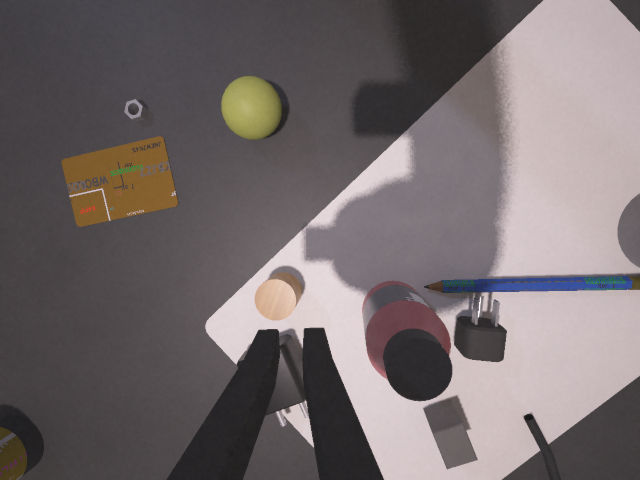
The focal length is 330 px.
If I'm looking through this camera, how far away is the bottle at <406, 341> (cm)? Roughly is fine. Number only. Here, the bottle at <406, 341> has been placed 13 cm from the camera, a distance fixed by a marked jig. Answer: 13
